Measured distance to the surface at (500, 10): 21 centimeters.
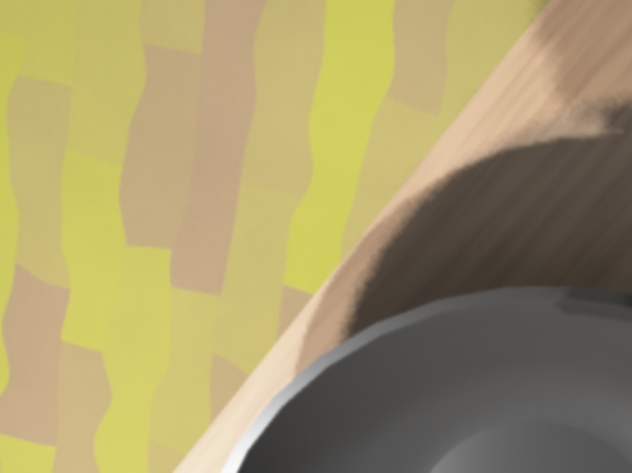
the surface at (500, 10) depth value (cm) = 21
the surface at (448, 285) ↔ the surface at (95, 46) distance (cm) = 12.8
